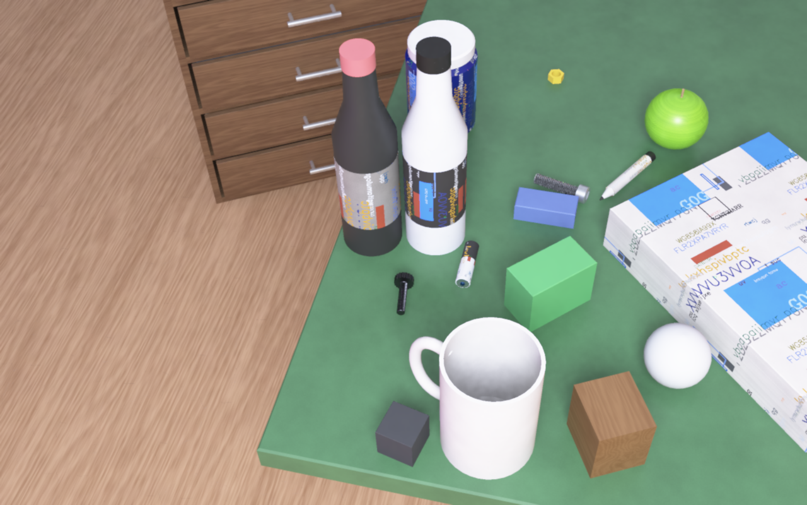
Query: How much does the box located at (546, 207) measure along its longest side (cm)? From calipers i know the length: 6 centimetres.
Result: 6
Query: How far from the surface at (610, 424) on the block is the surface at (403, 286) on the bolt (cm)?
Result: 24.4
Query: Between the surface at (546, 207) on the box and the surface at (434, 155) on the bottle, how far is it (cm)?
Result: 16.1
